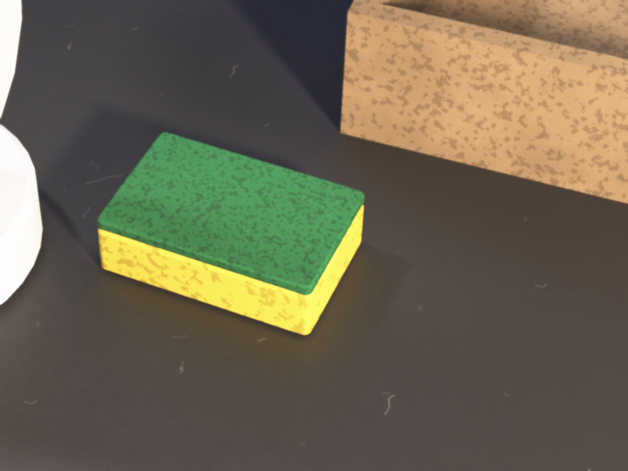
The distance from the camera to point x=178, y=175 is 676 mm.
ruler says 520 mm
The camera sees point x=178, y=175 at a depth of 520 mm.
